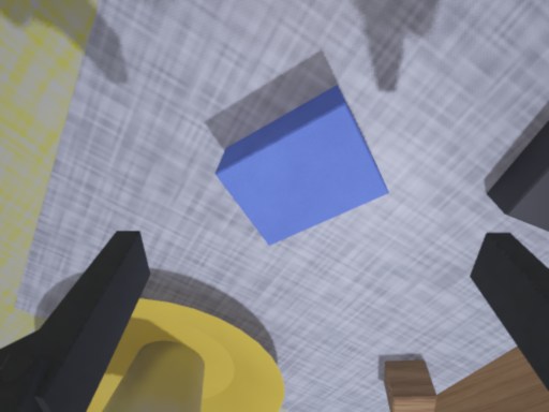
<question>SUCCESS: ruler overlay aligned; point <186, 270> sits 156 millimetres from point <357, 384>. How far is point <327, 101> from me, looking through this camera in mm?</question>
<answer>133</answer>
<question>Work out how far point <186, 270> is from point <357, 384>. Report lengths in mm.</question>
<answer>156</answer>
